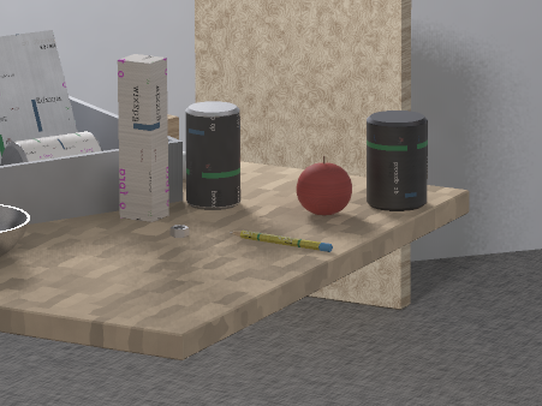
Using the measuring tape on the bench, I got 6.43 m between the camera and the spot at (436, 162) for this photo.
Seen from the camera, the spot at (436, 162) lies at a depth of 6.43 m.
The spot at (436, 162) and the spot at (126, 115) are 2.61 m apart.
